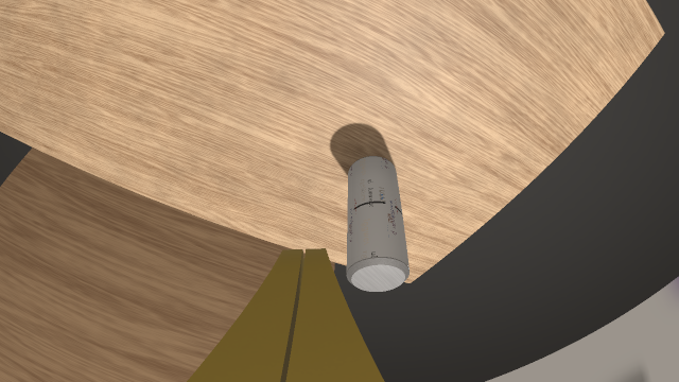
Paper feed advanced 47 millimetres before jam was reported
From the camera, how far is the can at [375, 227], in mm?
271

